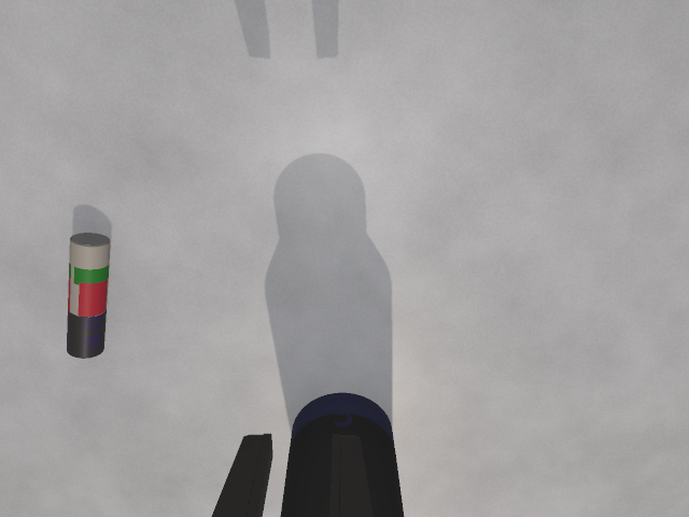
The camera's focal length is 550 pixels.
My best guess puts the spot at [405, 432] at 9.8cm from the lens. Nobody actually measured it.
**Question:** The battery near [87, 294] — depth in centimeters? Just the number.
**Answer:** 21.3

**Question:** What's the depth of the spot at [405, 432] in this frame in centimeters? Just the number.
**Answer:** 25.4

